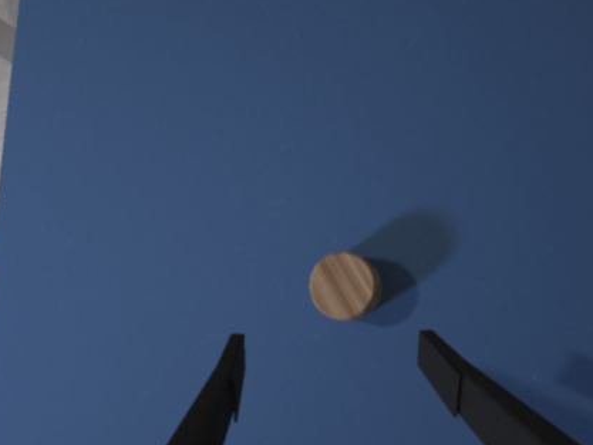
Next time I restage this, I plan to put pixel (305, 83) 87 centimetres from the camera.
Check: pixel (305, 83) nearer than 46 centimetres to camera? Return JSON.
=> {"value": true}
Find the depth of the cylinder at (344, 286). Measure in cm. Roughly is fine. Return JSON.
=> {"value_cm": 21}
